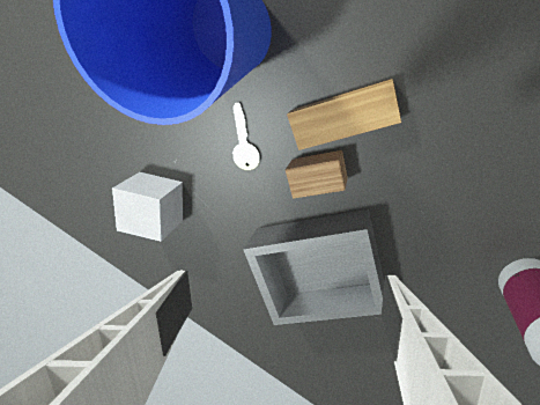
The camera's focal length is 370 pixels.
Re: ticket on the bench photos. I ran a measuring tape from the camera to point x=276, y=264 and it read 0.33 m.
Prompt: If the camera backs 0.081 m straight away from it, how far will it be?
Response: 0.411 m.

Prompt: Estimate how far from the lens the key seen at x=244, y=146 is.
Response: 0.292 m.

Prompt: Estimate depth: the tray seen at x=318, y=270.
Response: 0.321 m.

